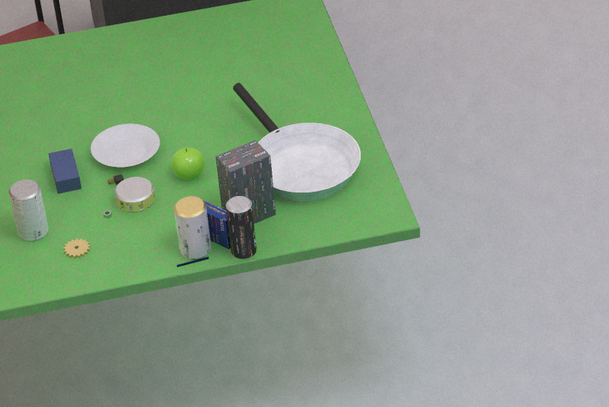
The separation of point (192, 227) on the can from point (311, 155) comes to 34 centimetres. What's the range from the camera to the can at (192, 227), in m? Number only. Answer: 3.04
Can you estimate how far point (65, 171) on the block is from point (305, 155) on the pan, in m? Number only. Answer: 0.44
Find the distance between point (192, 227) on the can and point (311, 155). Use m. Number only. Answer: 0.34
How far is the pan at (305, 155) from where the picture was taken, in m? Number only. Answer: 3.28
